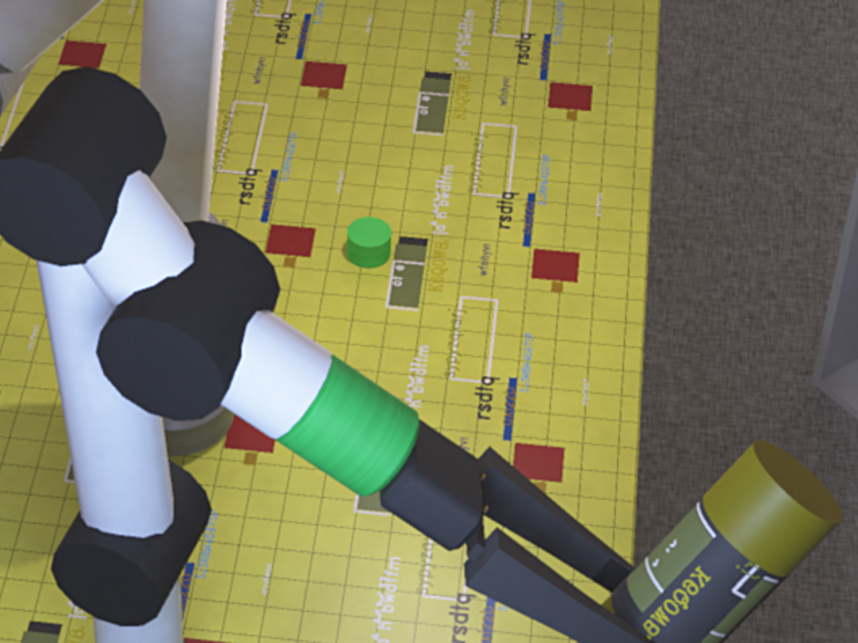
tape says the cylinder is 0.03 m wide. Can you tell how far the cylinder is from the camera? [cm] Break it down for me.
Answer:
Actual size = 3.0 cm (from the question)
Endpoints: (347, 242), (390, 242)
Apparent size = 390 - 347 = 43 px
Focal length ≈ 2450 px
Distance from the camera = focal length · actual size / apparent size = 2450 · 3.0 / 43 = 170.9 cm
